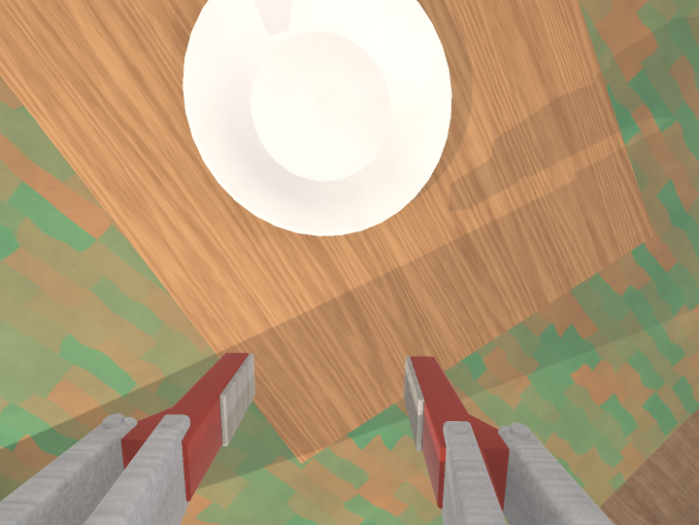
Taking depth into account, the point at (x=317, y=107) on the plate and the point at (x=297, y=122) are 18 mm apart.
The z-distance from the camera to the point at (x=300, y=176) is 250 mm.
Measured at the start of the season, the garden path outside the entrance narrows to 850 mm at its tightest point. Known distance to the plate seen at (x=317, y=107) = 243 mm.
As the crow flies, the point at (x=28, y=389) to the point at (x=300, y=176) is 246 mm.
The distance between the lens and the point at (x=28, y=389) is 249 mm.
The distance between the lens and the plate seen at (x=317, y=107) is 243 mm.
